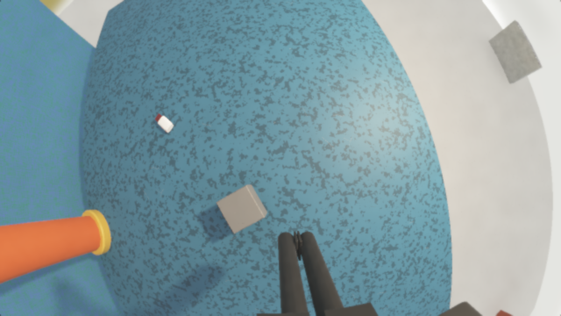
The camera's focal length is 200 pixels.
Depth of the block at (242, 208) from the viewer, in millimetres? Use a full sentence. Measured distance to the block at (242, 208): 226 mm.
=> The block at (242, 208) is at a depth of 226 mm.
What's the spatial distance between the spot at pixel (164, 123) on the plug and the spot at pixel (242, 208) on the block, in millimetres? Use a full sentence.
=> Going straight from the spot at pixel (164, 123) on the plug to the spot at pixel (242, 208) on the block covers 186 mm.
